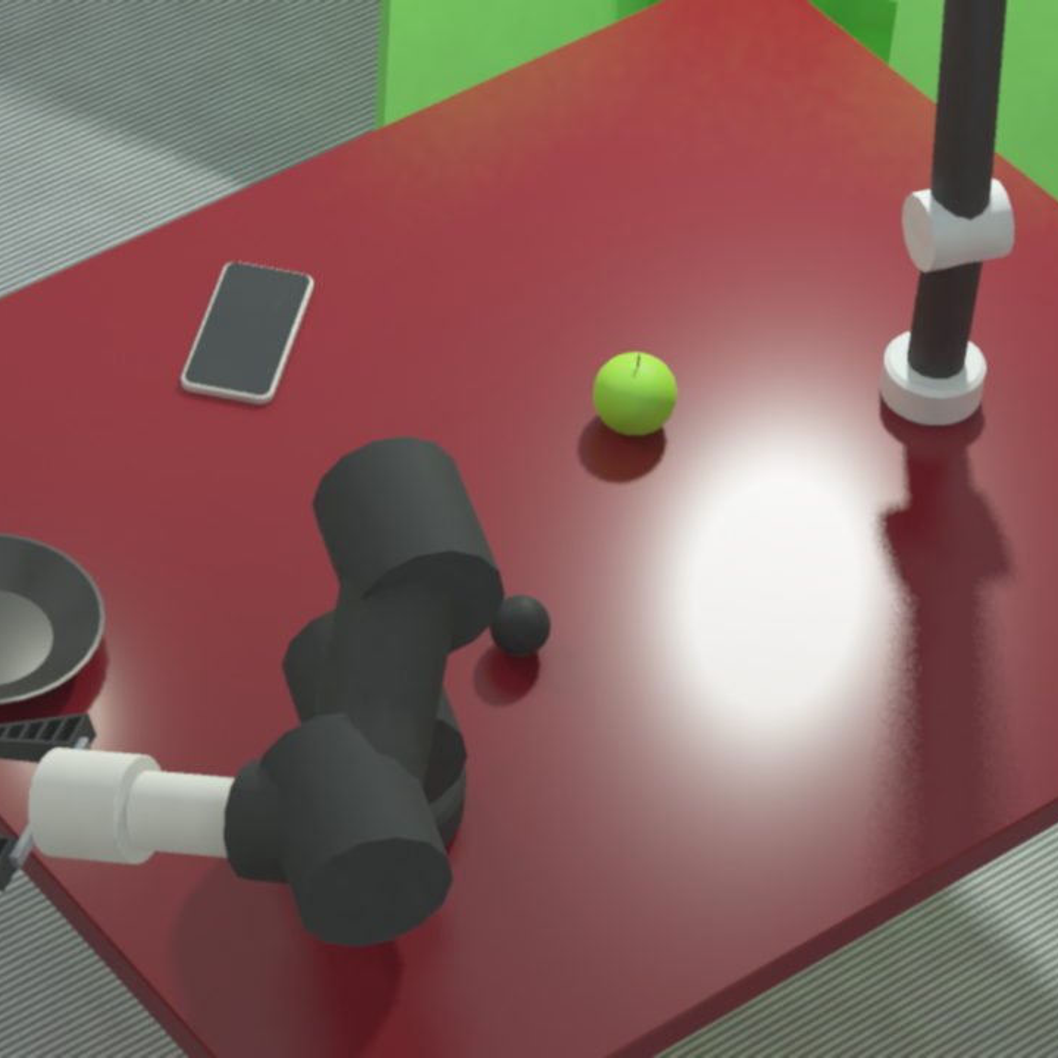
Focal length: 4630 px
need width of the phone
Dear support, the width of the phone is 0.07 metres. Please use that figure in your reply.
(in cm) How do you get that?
Real span = 7.0 cm (as stated)
So the width is 7.0 cm.
